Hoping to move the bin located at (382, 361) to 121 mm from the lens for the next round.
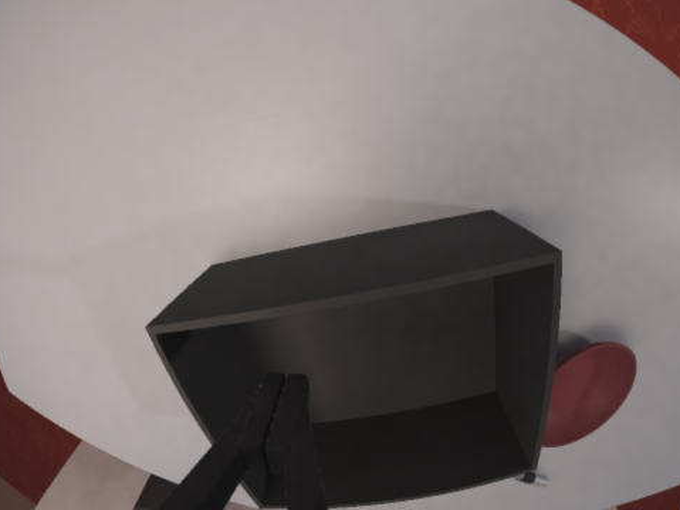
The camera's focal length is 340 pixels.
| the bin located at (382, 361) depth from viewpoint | 227 mm |
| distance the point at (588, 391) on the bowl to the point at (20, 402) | 2838 mm |
